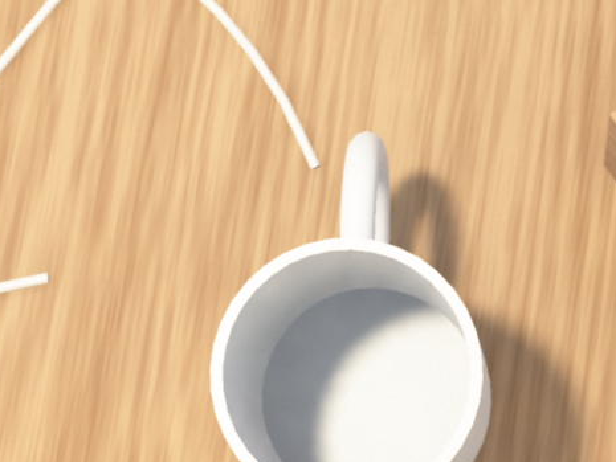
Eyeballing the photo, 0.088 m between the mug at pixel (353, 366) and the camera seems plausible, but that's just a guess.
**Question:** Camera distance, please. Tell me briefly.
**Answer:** Roughly 0.695 m.

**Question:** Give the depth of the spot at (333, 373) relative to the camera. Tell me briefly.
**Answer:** Maybe 0.696 m.

